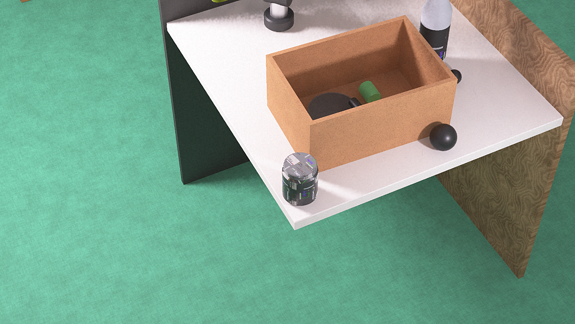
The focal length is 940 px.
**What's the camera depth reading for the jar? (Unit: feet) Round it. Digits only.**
7

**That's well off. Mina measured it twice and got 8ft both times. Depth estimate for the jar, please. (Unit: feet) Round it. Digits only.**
8

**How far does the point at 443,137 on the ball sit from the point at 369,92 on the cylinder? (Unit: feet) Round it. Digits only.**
1

